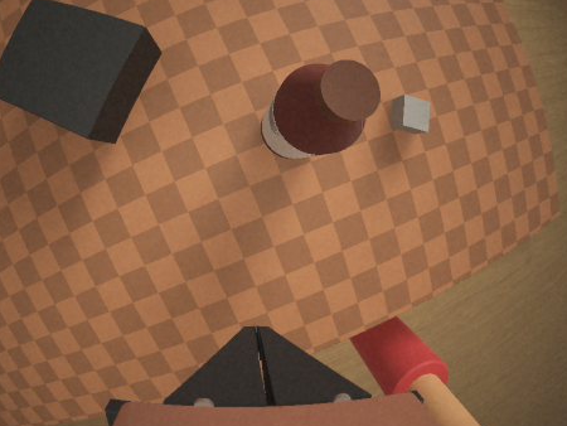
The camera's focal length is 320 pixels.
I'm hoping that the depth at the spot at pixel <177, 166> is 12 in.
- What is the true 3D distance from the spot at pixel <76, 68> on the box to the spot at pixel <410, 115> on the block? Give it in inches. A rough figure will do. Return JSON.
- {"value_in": 12}
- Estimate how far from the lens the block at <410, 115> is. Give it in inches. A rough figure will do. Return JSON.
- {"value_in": 11}
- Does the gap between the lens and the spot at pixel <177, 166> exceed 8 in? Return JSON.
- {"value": true}
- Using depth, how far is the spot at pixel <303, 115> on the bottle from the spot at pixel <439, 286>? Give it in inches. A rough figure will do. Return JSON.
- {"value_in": 11}
